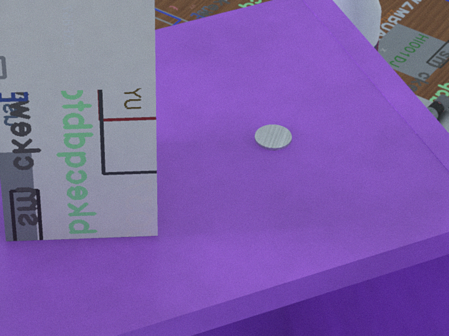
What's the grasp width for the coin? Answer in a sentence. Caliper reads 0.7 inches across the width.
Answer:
The width across the coin works out to 0.7 inches.
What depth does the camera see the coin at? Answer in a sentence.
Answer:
The distance from the camera to the coin is 33.7 inches.
